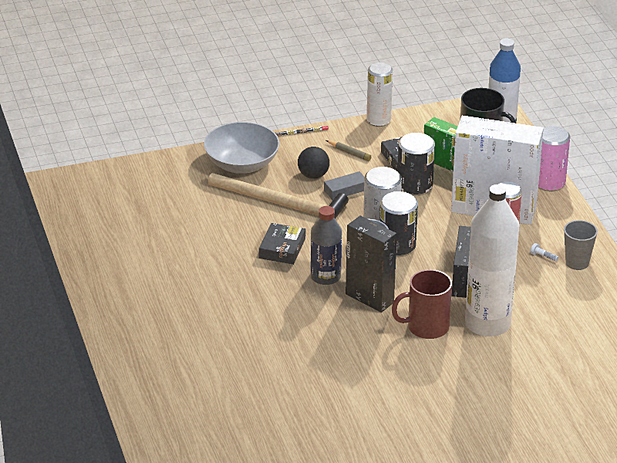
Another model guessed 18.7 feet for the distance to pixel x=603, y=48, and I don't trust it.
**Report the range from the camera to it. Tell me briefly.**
Depth: 21.2 feet.

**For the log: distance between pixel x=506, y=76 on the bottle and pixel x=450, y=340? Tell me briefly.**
Roughly 2.4 feet in a straight line.

